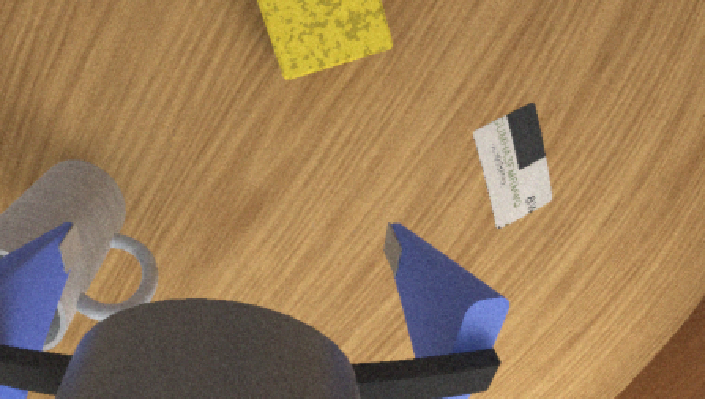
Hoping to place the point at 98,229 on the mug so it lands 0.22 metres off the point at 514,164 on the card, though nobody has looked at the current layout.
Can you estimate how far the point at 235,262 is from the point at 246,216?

About 0.038 metres, straight-line.

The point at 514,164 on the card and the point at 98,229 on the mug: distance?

Straight line: 0.283 metres.

